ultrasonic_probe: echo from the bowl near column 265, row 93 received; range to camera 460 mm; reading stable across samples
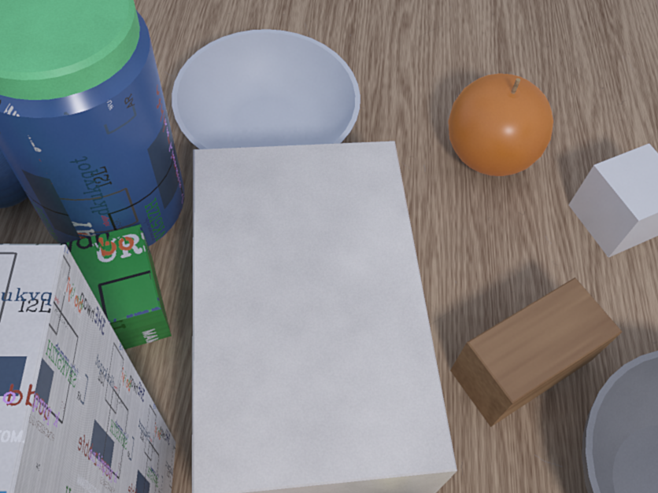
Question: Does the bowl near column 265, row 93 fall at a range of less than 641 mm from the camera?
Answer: yep

